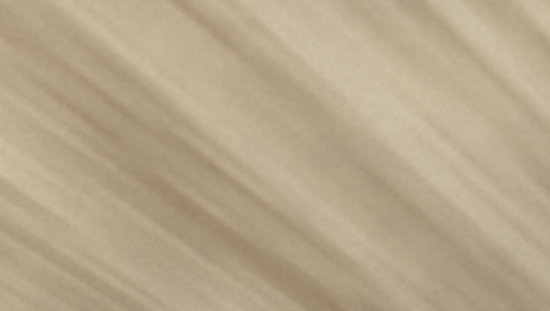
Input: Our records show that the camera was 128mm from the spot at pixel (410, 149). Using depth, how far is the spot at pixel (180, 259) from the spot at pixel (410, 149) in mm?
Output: 44
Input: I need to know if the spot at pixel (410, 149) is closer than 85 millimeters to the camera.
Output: Nope
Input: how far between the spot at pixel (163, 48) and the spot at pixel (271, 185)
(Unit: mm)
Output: 31
